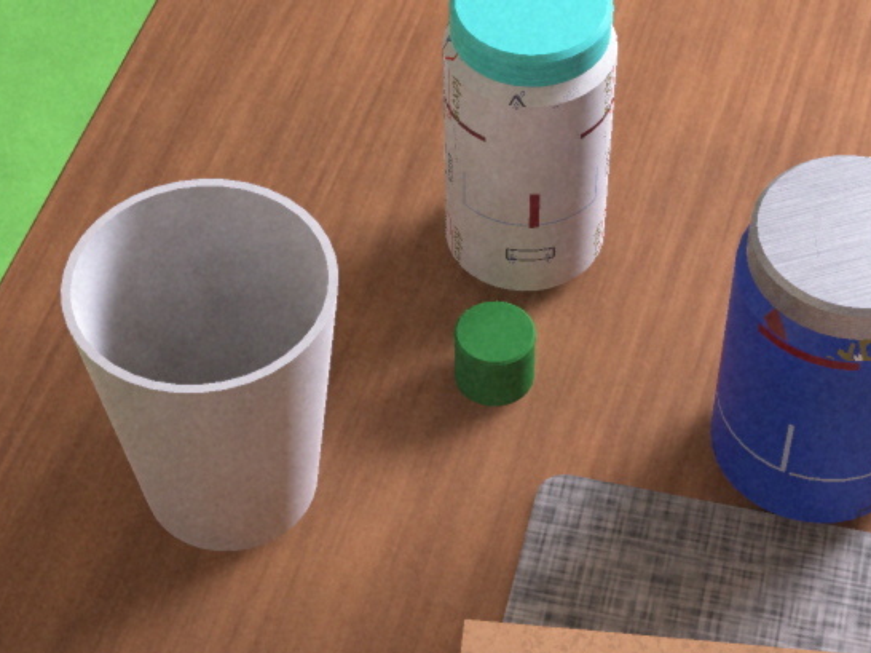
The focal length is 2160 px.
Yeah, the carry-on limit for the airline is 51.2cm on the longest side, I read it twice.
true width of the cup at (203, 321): 7.9cm
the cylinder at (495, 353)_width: 2.8cm
